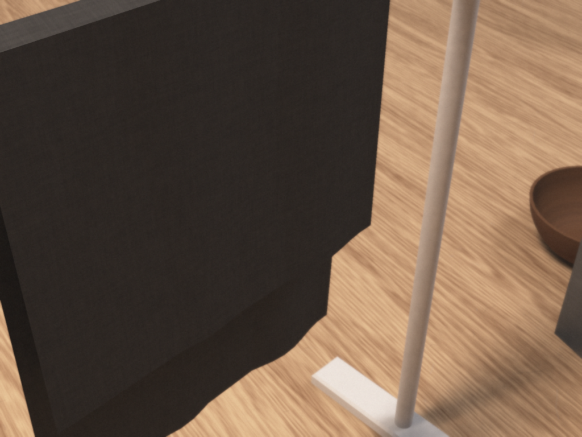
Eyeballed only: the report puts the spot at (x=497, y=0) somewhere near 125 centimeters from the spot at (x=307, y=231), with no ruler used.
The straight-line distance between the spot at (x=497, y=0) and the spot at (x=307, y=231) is 103 centimeters.
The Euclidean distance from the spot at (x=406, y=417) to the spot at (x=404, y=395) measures 2 centimeters.
